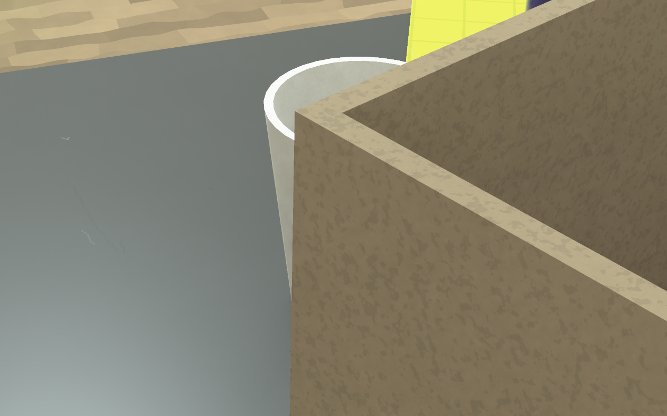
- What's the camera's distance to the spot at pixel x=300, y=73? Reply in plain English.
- Measured from the camera, the spot at pixel x=300, y=73 is 0.446 metres away.
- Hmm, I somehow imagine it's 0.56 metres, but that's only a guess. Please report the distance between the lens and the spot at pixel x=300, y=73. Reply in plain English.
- The depth at the spot at pixel x=300, y=73 is 0.446 metres.
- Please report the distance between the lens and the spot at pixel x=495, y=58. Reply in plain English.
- The range from the camera to the spot at pixel x=495, y=58 is 0.267 metres.
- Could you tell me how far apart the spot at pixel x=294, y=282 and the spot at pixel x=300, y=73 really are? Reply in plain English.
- In the real scene, the spot at pixel x=294, y=282 and the spot at pixel x=300, y=73 are separated by 0.194 metres, point to point.
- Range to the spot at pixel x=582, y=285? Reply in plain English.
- Along the camera's viewing axis, the spot at pixel x=582, y=285 is 0.203 metres out.
